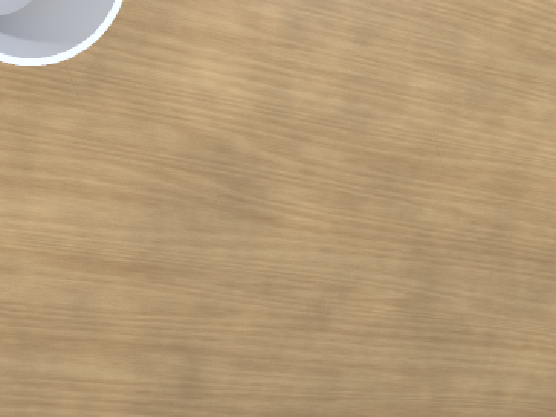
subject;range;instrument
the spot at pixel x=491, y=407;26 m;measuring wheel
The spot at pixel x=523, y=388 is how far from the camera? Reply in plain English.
The spot at pixel x=523, y=388 sits about 26 in away.
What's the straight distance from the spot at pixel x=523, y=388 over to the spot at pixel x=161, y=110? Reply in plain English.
Roughly 12.9 in in a straight line.
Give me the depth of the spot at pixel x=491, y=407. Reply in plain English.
I think there's been a mix-up: it looks like 25.7 in, not 26 m.
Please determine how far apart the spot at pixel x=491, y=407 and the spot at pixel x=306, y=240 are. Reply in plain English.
Estimated: 7.7 in.
